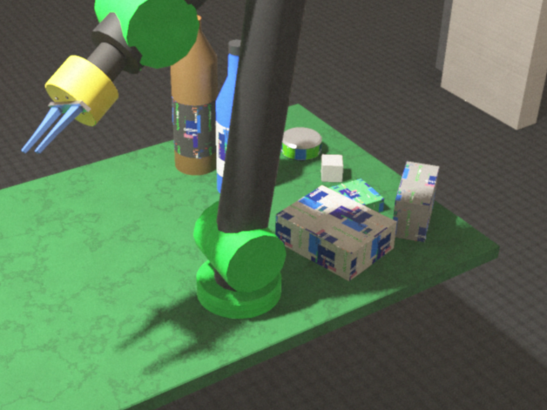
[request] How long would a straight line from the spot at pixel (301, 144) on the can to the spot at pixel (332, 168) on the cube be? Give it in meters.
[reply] approx. 0.1 metres
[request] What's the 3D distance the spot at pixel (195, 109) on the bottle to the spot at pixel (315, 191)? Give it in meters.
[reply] approx. 0.3 metres
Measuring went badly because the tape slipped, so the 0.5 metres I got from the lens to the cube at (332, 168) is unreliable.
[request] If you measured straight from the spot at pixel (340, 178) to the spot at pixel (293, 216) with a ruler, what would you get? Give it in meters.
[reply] approx. 0.2 metres
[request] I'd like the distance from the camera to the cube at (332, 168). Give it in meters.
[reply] approx. 1.7 metres
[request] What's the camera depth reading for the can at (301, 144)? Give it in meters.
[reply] approx. 1.8 metres
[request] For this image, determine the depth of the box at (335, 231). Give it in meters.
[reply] approx. 1.5 metres
